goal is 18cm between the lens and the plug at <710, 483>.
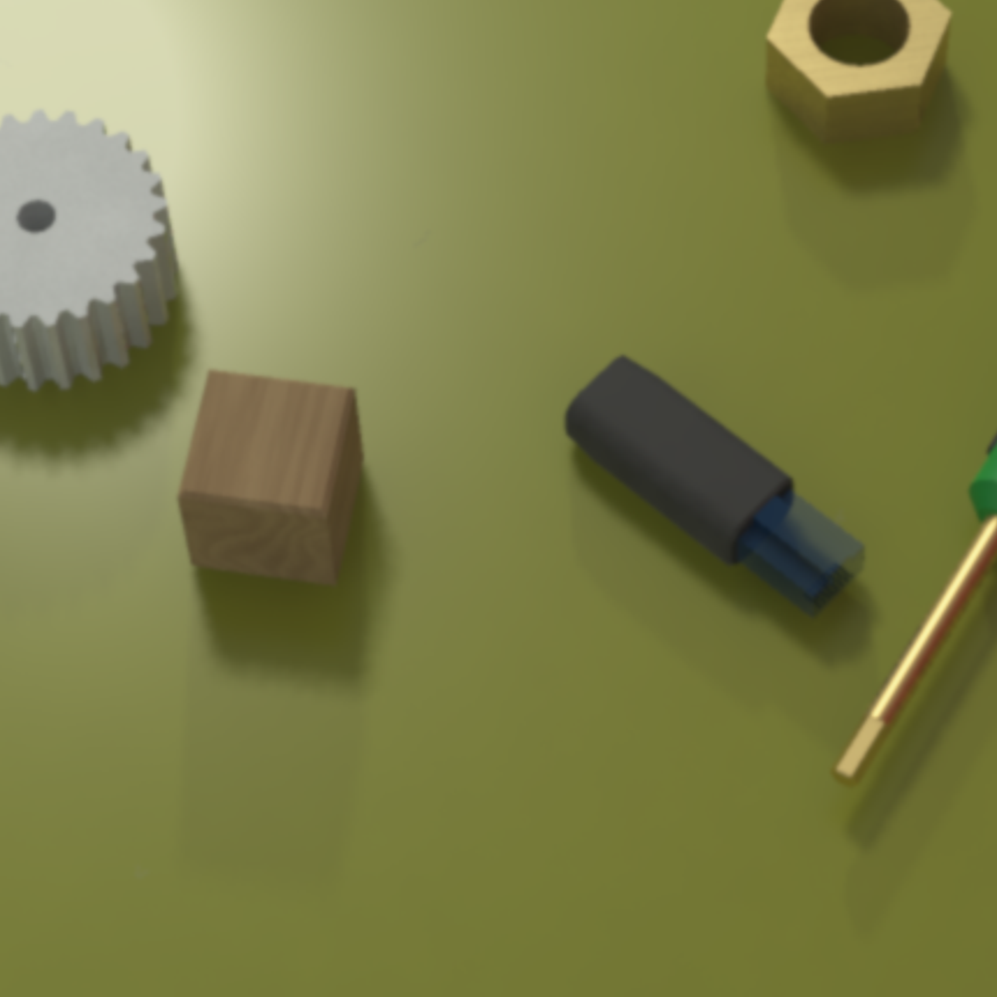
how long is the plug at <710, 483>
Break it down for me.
Distance from the camera ~ 59.5 cm
Endpoints: (588, 388), (842, 585)
Span in the image = sqrt((842 - 588)**2 + (585 - 388)**2) = 321 px
Focal length ~ 3990 px
True span = distance from the camera * span in the image / focal length = 59.5 * 321 / 3990 = 4.8 cm
